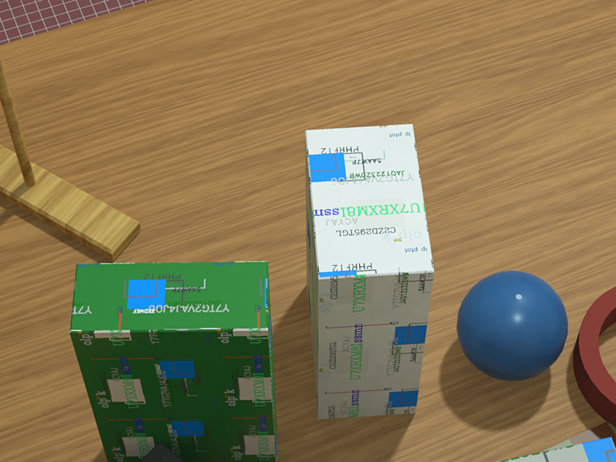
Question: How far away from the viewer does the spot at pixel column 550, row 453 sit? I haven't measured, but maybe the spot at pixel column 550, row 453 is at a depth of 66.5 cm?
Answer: approx. 76.5 cm

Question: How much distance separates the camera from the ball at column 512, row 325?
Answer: approx. 79.9 cm

